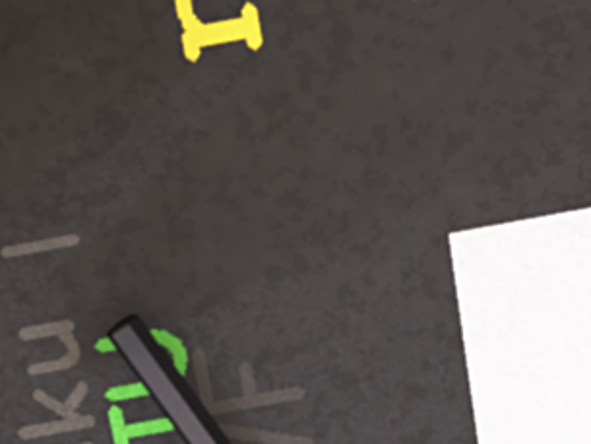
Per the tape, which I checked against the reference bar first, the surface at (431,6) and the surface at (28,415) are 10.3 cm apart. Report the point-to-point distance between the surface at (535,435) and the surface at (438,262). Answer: approximately 3.9 cm
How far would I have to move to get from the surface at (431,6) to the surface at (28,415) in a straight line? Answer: 10.3 cm
